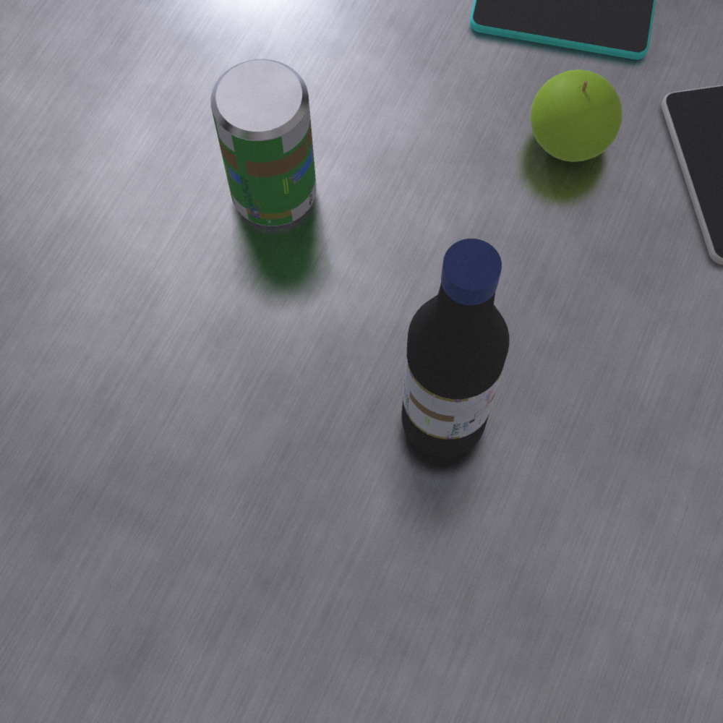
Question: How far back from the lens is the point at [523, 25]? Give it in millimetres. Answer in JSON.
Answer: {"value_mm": 884}

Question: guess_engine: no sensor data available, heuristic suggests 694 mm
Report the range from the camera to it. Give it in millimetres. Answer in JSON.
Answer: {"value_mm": 884}

